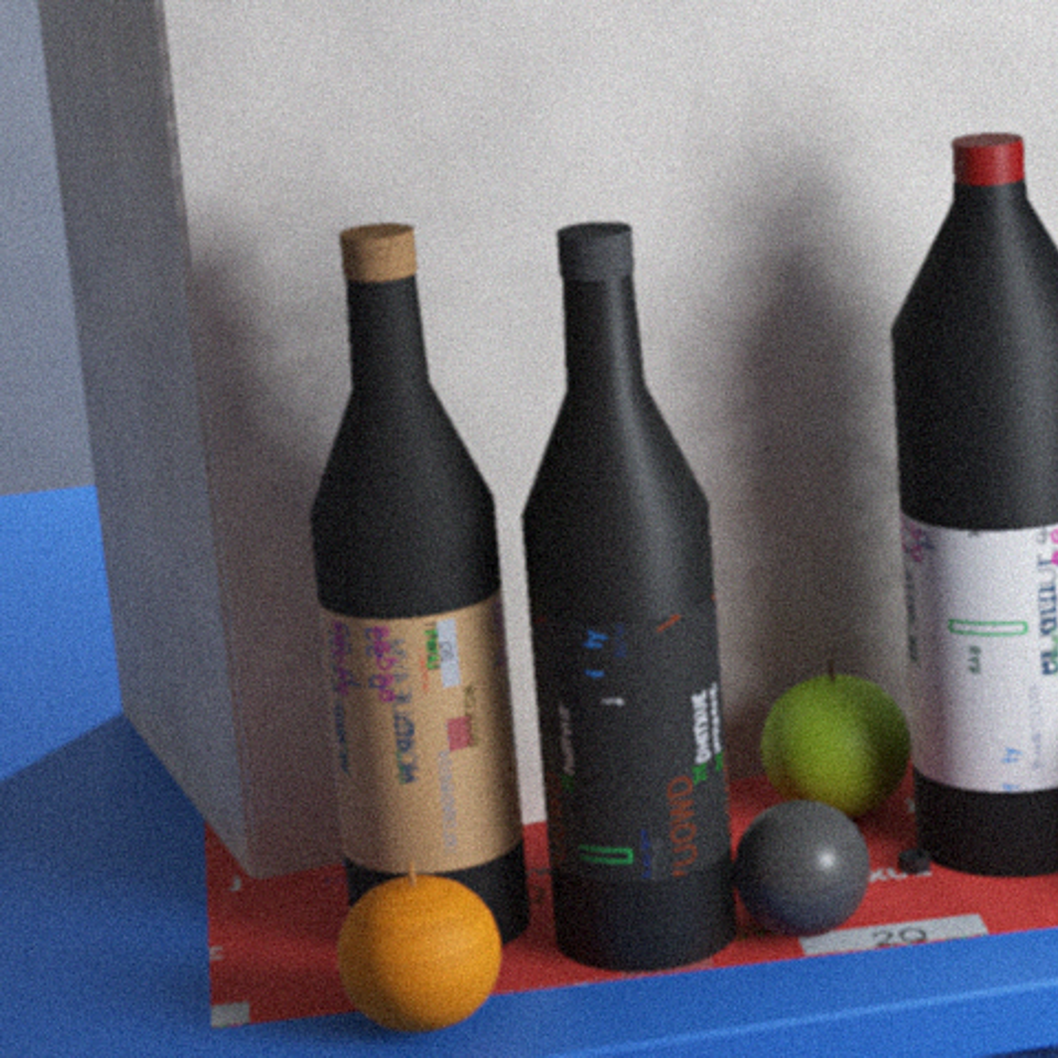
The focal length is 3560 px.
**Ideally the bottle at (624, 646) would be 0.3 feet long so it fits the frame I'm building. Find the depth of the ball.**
4.7 feet

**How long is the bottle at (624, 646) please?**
1 foot

